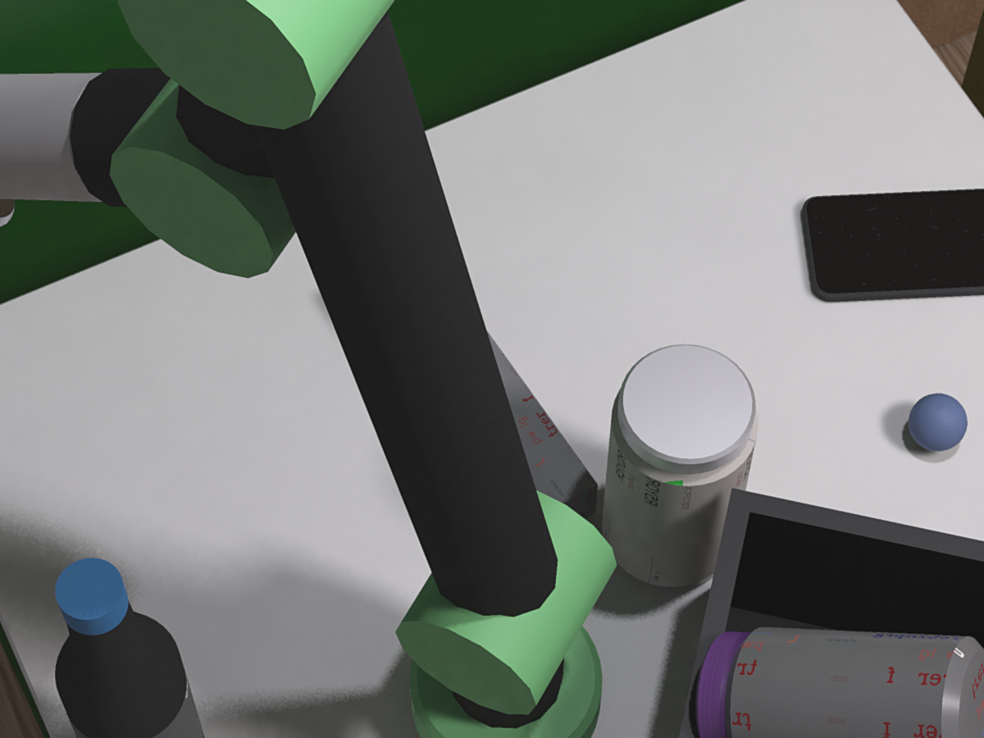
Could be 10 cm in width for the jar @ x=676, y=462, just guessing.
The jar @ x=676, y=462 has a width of 7 cm.
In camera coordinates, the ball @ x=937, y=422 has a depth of 132 cm.
